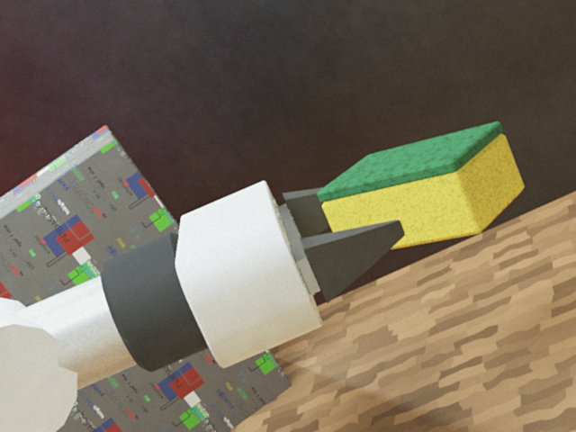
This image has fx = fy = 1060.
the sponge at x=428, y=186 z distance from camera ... 51.4 cm
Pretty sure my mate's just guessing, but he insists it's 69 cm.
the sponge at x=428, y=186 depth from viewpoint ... 51.4 cm
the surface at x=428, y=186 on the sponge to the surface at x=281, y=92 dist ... 47.4 cm
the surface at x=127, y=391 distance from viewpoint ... 69.9 cm
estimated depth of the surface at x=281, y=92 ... 97.2 cm
